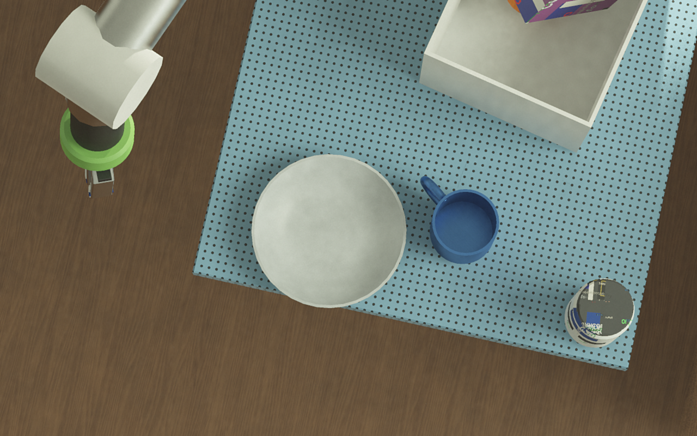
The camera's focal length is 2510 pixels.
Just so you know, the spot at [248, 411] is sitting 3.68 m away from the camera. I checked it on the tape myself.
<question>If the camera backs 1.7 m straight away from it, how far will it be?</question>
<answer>5.38 m</answer>
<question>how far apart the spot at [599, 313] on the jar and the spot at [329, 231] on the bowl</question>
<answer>0.34 m</answer>
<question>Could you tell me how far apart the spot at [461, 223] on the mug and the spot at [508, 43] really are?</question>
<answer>0.22 m</answer>
